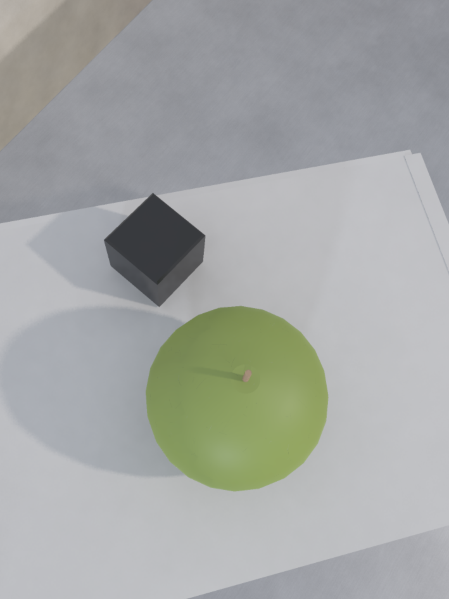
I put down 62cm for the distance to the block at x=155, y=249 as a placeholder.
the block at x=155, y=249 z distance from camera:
29.2cm
